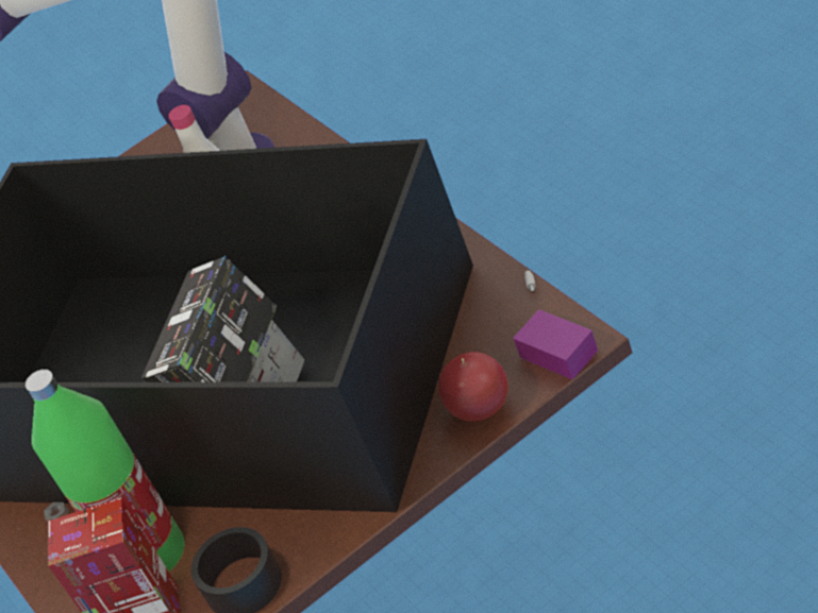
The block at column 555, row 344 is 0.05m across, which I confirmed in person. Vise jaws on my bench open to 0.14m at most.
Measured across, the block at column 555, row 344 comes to 0.05m.
